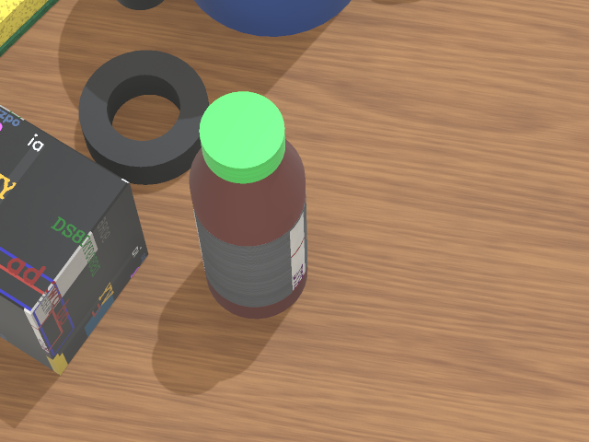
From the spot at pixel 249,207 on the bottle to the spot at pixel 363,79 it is 6 in.
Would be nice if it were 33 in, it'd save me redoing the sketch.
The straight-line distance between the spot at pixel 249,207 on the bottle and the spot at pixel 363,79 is 6 in.
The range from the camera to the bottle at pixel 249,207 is 24 in.
